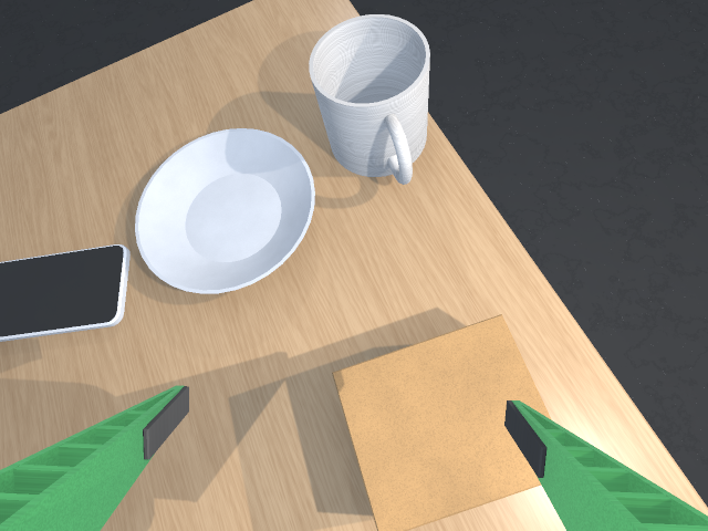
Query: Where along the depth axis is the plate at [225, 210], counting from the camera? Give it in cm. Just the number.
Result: 38.6
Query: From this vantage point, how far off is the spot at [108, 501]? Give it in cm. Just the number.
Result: 10.2
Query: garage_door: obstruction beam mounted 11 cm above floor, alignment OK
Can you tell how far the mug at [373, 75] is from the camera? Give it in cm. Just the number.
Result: 38.6
